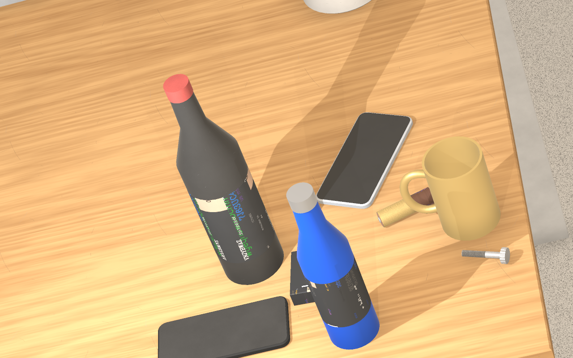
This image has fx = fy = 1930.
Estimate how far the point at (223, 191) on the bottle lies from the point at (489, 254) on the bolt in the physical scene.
About 0.32 metres.
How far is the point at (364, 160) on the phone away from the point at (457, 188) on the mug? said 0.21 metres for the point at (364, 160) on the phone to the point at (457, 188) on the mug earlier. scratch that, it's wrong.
Close to 0.22 metres.
